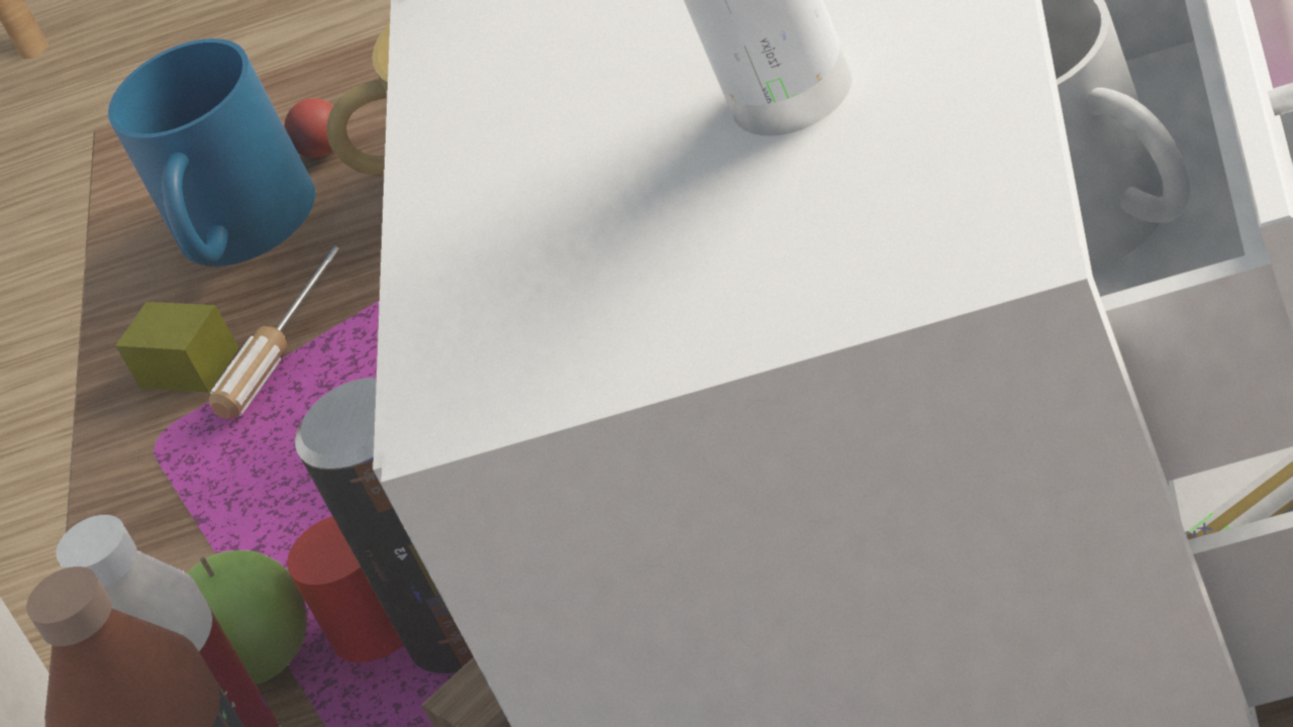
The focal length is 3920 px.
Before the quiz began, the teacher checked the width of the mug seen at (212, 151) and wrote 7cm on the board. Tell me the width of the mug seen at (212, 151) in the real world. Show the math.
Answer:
True size = 7.0 cm (given)
So the width is 7.0 cm.
